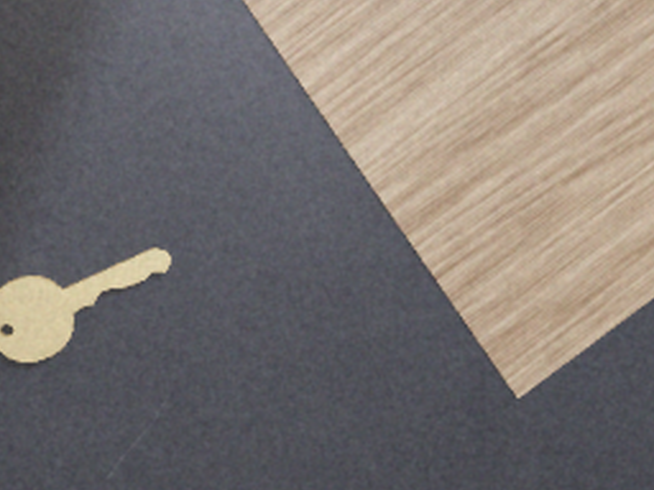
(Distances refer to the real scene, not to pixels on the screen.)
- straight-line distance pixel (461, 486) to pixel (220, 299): 4 inches
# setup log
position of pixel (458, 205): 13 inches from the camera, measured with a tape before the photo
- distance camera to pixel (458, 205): 13 inches
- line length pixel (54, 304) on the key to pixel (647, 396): 7.7 inches
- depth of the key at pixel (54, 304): 11.8 inches
